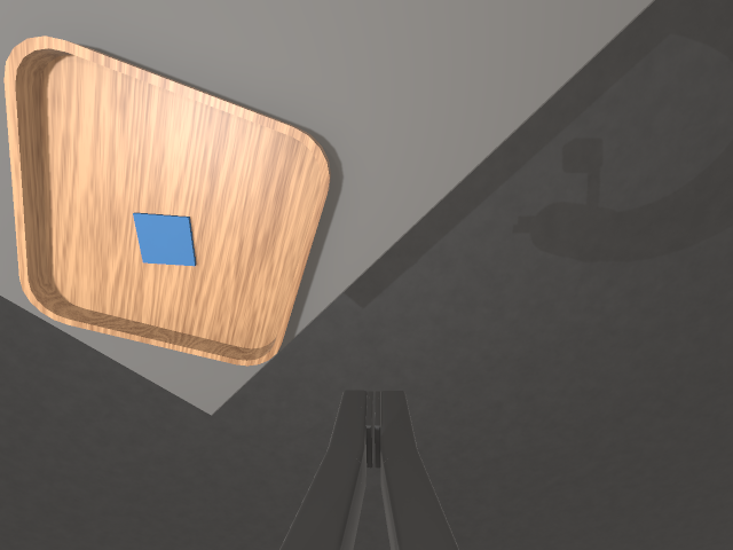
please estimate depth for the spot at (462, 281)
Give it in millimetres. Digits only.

1160

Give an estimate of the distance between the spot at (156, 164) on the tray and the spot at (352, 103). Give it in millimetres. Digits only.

184

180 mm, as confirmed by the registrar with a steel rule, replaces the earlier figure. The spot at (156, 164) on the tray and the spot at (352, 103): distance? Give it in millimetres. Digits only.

180

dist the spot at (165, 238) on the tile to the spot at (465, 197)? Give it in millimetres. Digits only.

893

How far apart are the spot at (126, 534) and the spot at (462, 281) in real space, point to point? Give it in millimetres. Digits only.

2108

